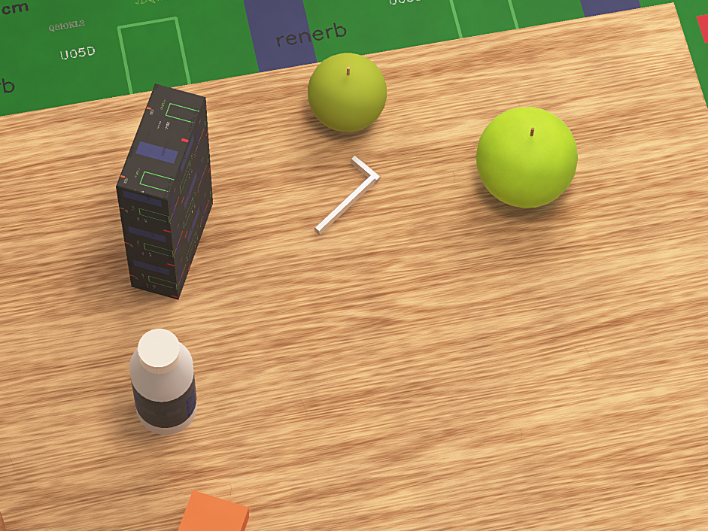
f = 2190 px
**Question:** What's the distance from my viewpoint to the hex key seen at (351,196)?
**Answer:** 1.75 m.

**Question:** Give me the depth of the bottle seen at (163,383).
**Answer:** 1.58 m.

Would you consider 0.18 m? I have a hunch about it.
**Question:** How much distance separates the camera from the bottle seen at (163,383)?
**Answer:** 1.58 m.

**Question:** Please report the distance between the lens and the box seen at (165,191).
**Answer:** 1.56 m.

